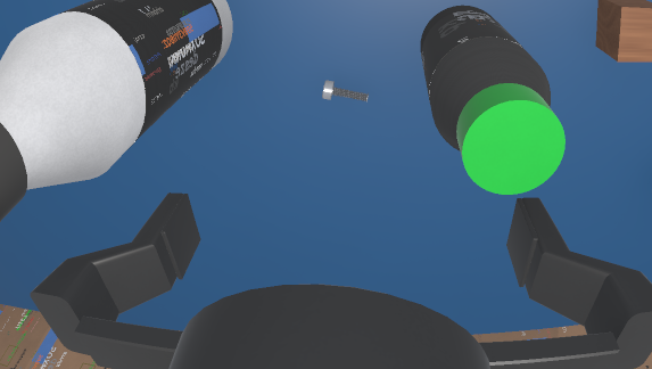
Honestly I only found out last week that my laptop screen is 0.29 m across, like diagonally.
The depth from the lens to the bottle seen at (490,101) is 0.11 m.
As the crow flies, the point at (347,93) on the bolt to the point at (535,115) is 0.12 m.
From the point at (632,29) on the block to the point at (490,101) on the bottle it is 0.11 m.
